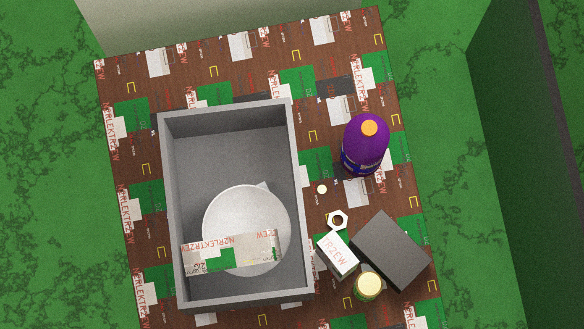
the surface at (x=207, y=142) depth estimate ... 2.74 meters
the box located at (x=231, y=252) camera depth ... 2.51 meters
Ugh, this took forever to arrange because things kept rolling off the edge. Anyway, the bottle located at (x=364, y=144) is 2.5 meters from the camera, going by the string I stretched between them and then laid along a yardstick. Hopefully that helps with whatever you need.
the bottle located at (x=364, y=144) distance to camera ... 2.5 meters
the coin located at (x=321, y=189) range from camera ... 2.76 meters
